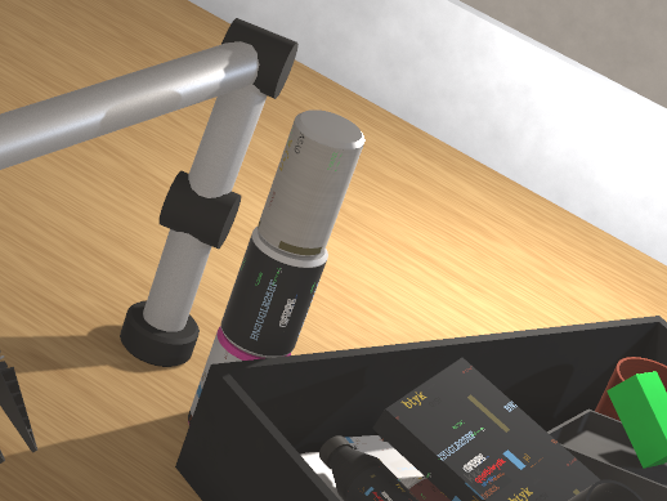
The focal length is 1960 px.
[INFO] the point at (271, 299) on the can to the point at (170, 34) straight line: 0.97 m
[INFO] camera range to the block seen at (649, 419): 1.93 m
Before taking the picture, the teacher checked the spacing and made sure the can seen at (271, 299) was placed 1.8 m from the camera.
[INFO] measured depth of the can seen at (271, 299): 1.8 m
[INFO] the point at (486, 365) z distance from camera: 2 m
